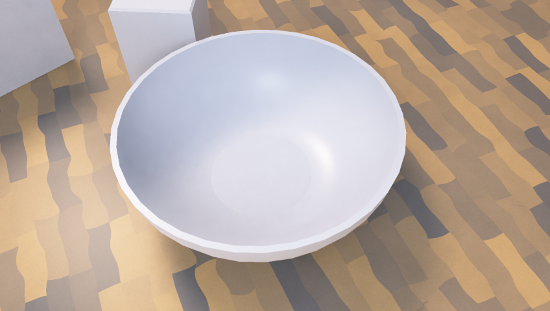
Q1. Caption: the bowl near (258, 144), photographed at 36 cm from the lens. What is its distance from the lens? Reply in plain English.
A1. 36 cm, as you mentioned.

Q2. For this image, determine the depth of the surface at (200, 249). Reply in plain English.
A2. 25.8 cm.

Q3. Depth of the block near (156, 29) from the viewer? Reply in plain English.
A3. 35.6 cm from the camera.

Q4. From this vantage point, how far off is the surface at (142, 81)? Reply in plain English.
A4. 32.5 cm from the camera.

